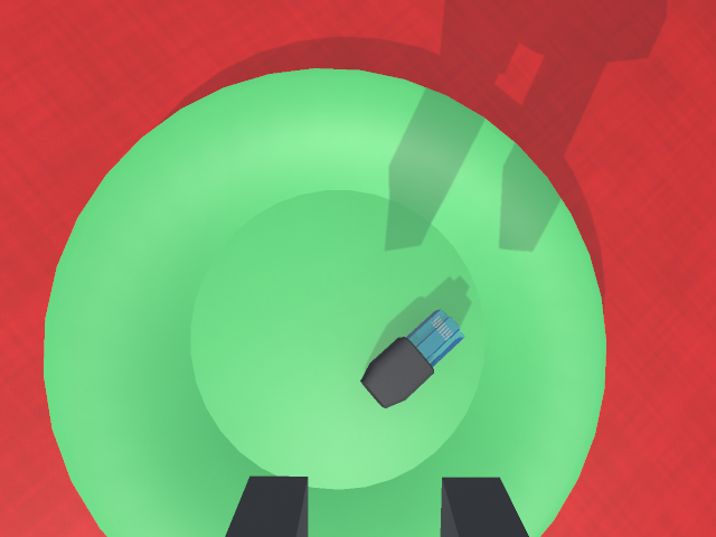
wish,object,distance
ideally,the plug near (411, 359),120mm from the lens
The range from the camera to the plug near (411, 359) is 167mm.
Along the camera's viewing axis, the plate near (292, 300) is 176mm out.
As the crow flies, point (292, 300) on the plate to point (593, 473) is 119mm.
